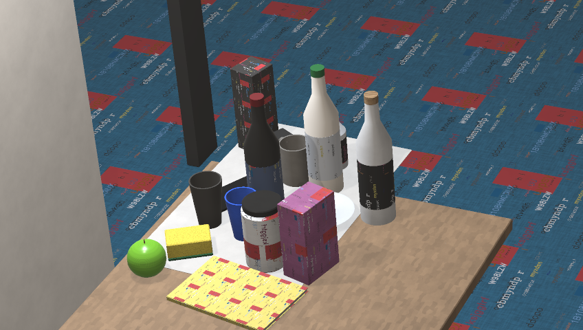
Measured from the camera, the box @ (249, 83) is 4.19 metres away.
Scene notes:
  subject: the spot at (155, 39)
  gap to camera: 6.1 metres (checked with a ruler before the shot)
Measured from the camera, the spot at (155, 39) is 6.1 metres away.
